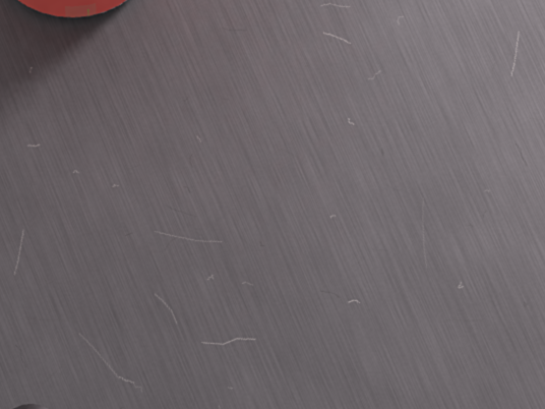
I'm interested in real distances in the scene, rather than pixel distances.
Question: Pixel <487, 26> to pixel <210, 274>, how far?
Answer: 110 millimeters.

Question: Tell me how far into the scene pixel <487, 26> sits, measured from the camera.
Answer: 1019 millimeters.

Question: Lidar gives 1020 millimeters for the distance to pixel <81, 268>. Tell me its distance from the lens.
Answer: 1020 millimeters.

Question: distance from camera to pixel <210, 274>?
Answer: 1021 millimeters.

